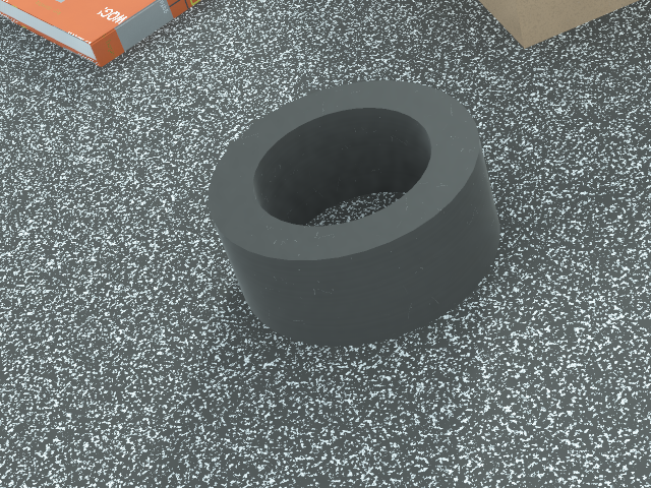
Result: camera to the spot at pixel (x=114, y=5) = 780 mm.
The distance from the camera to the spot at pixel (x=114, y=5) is 780 mm.
